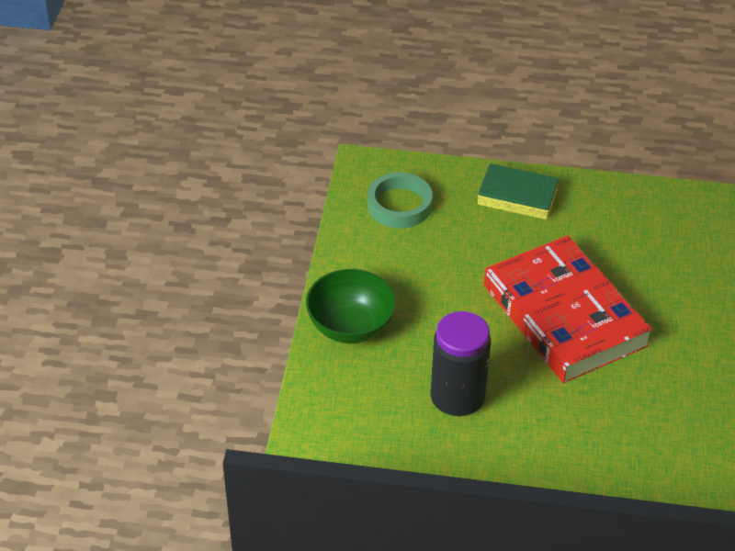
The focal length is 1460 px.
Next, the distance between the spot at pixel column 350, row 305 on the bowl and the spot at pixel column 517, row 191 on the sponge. Approx. 0.33 metres.
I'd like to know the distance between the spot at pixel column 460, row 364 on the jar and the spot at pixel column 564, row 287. Approx. 0.27 metres.
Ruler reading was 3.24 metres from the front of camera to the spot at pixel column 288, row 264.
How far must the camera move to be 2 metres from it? 1.24 metres.
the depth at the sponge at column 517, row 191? Approx. 2.18 metres.
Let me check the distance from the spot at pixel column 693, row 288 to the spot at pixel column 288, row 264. Approx. 1.32 metres.
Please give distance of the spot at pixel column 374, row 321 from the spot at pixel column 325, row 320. Approx. 0.07 metres.
